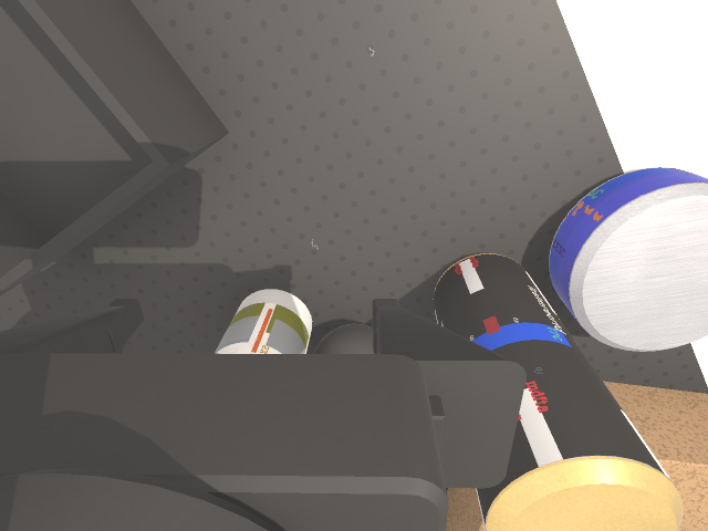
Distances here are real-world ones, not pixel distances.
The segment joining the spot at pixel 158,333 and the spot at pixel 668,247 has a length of 27 cm.
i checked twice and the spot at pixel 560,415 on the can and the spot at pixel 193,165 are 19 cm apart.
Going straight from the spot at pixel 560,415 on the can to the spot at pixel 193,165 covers 19 cm.
